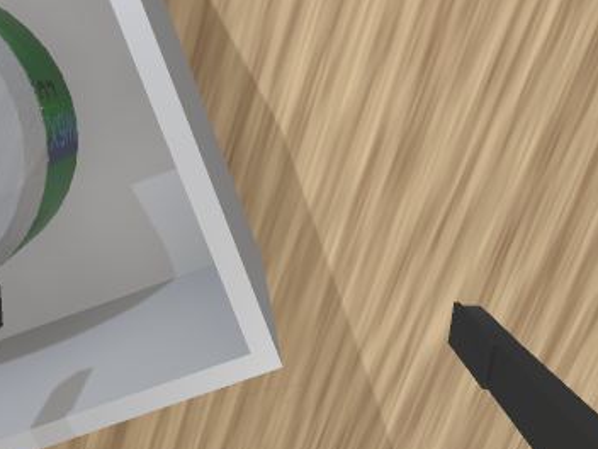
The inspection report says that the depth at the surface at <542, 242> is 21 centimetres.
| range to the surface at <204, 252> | 19 centimetres |
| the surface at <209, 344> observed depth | 14 centimetres |
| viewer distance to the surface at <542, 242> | 21 centimetres |
